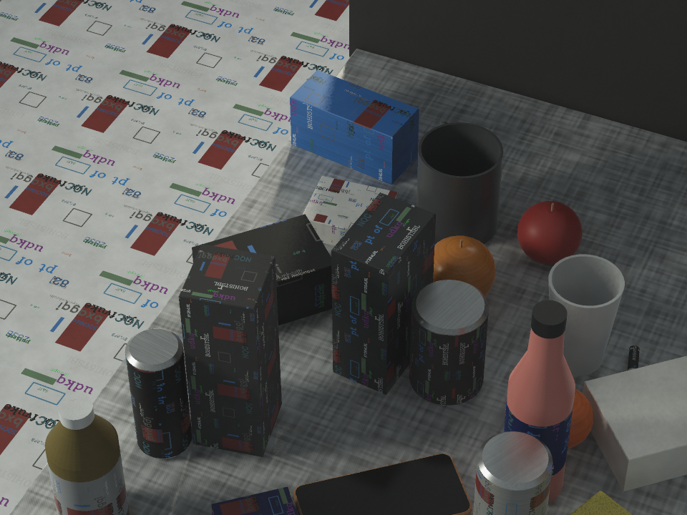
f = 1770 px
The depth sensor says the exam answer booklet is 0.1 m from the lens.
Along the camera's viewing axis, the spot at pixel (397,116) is 1.95 m out.
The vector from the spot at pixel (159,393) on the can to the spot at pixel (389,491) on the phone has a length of 0.23 m.
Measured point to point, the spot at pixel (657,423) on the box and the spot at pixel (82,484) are 0.54 m apart.
